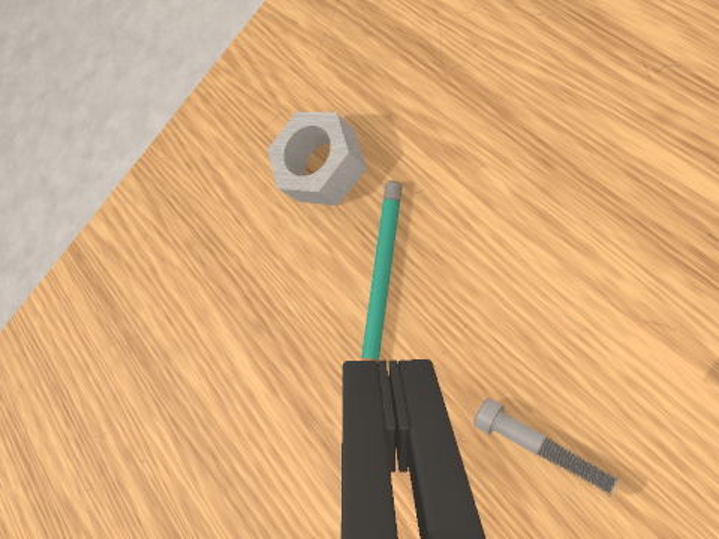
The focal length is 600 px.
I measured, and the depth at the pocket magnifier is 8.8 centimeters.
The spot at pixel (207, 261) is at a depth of 31.2 centimeters.
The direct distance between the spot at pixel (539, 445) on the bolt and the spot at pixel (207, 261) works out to 18.6 centimeters.
